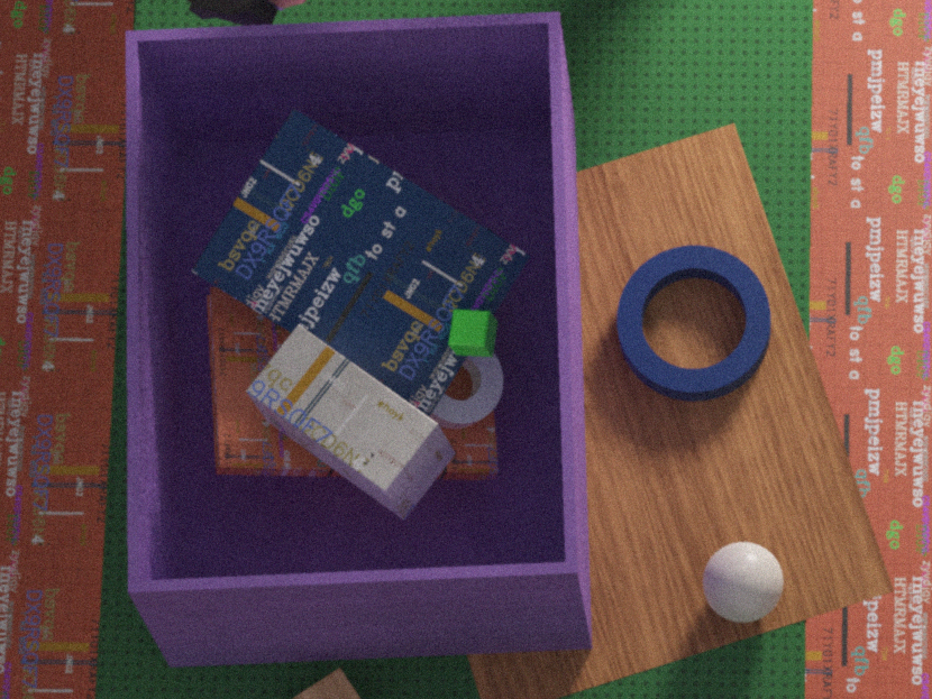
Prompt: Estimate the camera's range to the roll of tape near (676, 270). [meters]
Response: Approx. 3.5 meters.

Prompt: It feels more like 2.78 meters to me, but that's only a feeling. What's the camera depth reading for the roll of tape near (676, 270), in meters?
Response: Approx. 3.5 meters.

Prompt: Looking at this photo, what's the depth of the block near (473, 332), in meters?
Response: Approx. 3.34 meters.

